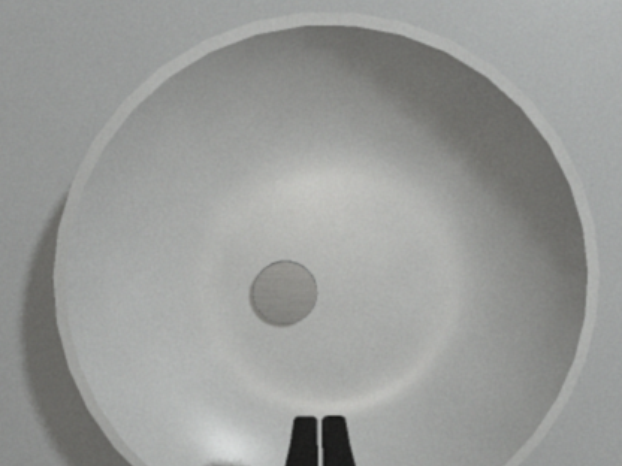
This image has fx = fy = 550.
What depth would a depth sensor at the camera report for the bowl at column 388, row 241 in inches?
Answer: The camera is separated from the bowl at column 388, row 241 by 6.4 inches.
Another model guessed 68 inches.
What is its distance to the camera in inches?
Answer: The camera is separated from the bowl at column 388, row 241 by 6.4 inches.
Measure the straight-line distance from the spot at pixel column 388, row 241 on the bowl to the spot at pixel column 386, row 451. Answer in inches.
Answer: The 3D distance between the spot at pixel column 388, row 241 on the bowl and the spot at pixel column 386, row 451 comes to 2.5 inches.
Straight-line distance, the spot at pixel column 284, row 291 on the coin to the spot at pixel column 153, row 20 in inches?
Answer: From the spot at pixel column 284, row 291 on the coin to the spot at pixel column 153, row 20 it is 3.4 inches.
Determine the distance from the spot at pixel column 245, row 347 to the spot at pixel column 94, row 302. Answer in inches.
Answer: The direct distance between the spot at pixel column 245, row 347 and the spot at pixel column 94, row 302 works out to 1.8 inches.
